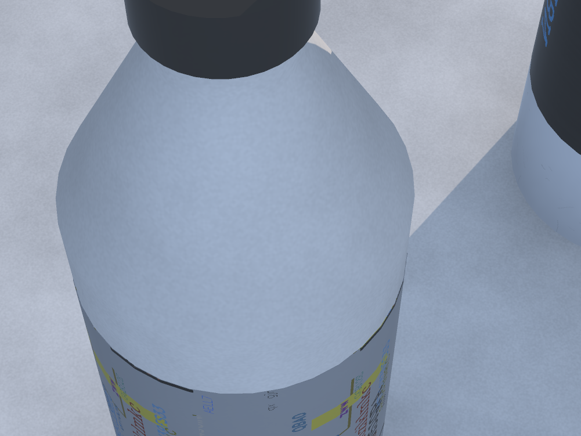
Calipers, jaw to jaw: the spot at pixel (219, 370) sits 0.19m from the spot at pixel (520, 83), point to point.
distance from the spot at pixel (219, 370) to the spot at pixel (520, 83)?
0.19m

